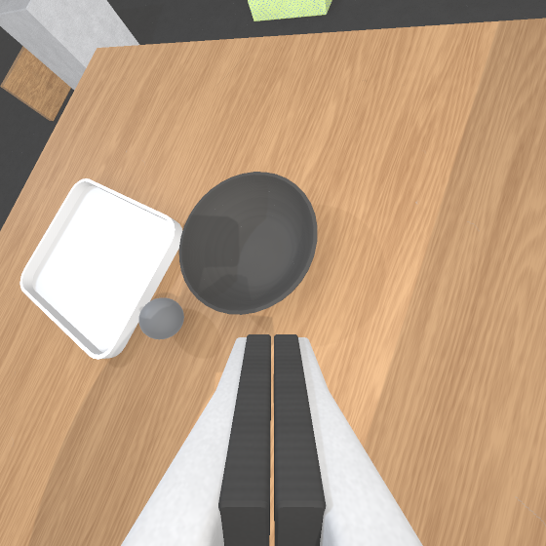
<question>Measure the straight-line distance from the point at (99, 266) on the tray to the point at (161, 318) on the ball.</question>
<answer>15.2 centimeters</answer>
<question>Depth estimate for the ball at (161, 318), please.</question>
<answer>21.7 centimeters</answer>
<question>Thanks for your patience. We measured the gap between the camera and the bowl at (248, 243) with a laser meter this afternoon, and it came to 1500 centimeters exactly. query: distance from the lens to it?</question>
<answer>It looks closer to 24.2 centimeters, so I'd double-check that 1500 centimeters.</answer>
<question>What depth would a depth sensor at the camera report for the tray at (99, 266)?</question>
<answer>30.2 centimeters</answer>
